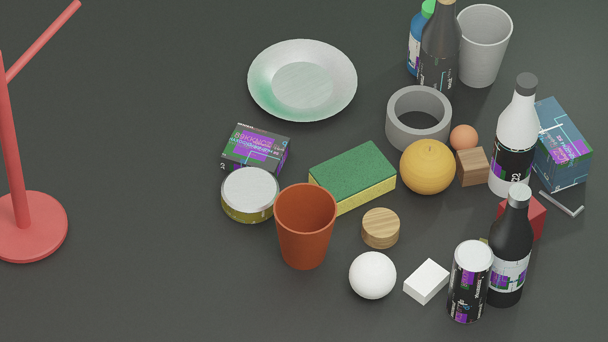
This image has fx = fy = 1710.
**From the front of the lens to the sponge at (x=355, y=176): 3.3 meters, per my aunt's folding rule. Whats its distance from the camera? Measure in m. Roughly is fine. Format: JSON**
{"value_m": 3.3}

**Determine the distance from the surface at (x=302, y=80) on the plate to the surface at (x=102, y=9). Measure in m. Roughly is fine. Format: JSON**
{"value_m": 0.5}

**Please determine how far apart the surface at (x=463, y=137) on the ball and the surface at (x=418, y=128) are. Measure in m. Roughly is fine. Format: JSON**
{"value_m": 0.1}

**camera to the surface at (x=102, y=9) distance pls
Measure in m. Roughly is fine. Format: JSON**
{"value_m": 3.6}

